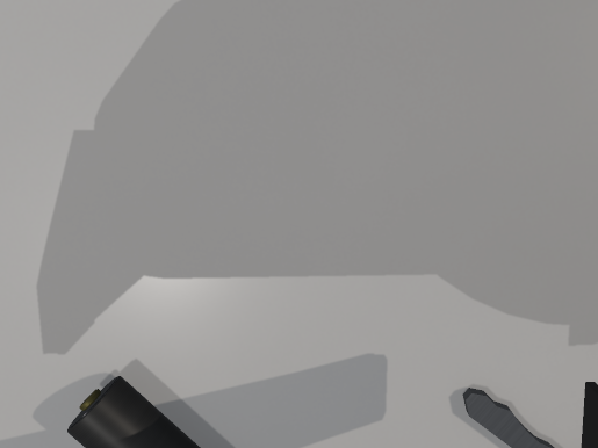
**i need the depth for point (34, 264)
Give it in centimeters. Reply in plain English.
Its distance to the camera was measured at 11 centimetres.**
Depth: 11 centimetres.

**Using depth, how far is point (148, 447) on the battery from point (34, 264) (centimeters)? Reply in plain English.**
It comes to 3.7 centimetres.

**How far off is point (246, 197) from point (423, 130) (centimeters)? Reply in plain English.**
Straight line: 3.2 centimetres.

